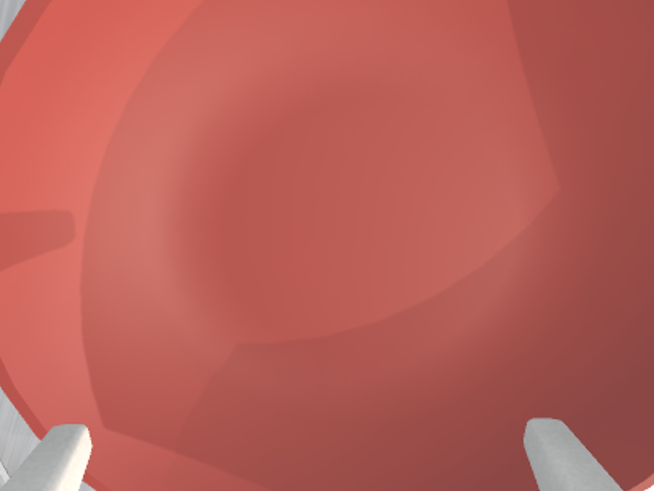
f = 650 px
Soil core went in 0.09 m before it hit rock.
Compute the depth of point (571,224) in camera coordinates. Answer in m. 0.16
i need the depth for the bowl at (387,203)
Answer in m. 0.15
